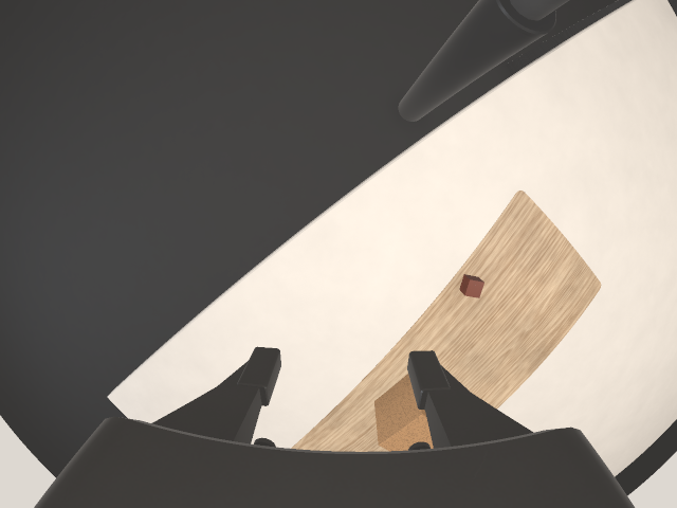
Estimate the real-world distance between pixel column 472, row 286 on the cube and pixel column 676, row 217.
17.3 inches.

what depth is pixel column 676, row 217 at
12 inches.

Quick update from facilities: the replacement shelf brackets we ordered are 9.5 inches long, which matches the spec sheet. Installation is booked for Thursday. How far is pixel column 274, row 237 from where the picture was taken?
43 inches.

